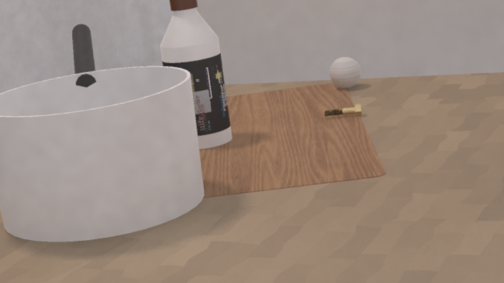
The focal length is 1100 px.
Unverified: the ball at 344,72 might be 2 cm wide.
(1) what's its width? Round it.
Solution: Probably around 4 cm.
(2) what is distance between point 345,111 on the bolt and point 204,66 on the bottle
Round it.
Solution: 18 cm or so.
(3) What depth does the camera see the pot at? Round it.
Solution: Around 94 cm.
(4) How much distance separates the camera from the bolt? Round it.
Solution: It's roughly 125 cm from the lens.
